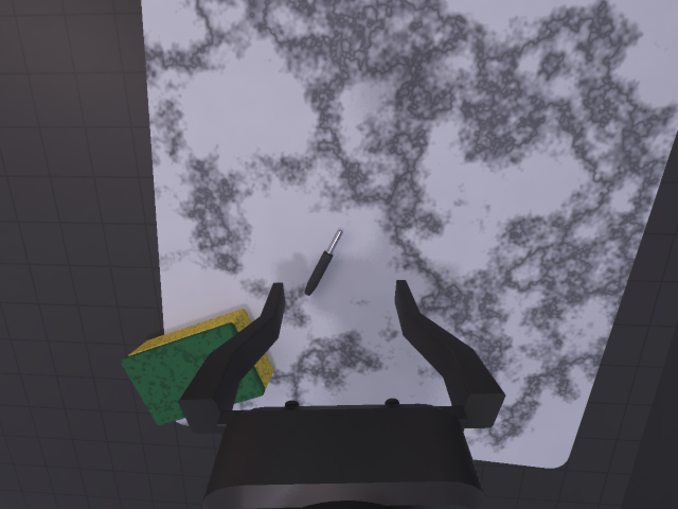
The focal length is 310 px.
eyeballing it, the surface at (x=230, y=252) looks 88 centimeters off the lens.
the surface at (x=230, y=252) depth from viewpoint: 22 centimeters
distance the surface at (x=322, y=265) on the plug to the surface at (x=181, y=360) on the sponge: 11 centimeters
